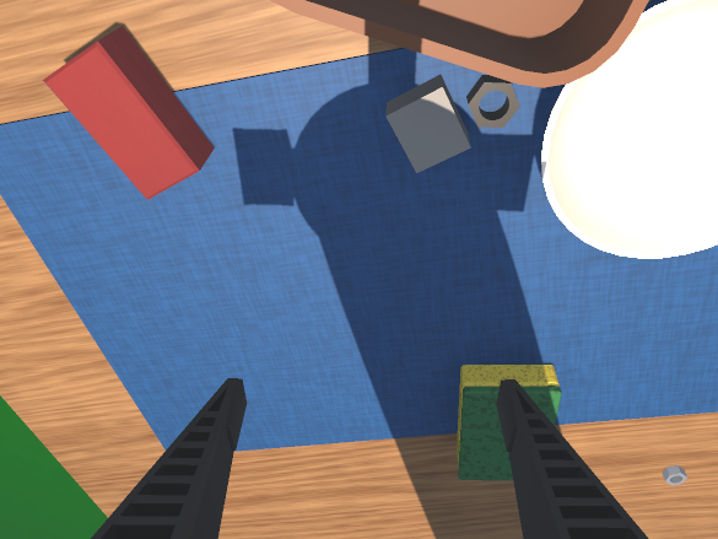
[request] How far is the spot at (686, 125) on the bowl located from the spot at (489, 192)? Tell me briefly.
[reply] roughly 8.9 cm
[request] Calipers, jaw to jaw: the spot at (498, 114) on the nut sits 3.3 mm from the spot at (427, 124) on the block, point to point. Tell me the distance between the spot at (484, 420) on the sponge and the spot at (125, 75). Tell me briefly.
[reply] Around 26.2 cm.
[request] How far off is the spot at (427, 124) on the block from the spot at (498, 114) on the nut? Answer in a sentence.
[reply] Roughly 3.3 cm. The 3.3 mm figure must have the wrong number or unit.
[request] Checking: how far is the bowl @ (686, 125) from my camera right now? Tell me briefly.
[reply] Close to 25.3 cm.
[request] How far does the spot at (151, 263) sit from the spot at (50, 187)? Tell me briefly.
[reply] About 6.2 cm, straight-line.
